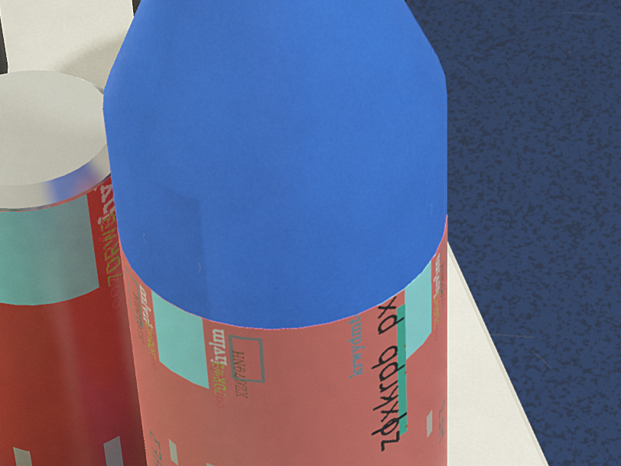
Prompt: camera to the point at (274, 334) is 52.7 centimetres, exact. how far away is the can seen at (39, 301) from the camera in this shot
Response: Depth: 61 centimetres.

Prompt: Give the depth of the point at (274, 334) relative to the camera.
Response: Depth: 52.7 centimetres.

